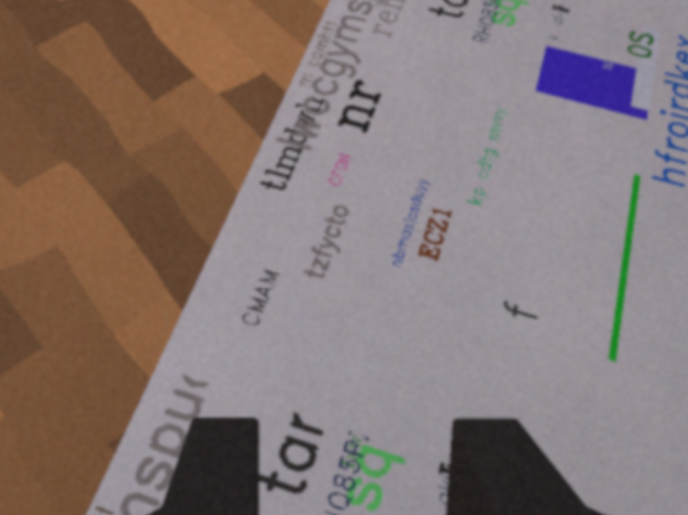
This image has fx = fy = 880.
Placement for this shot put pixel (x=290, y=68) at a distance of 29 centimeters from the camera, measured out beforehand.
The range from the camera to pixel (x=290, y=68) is 29 centimeters.
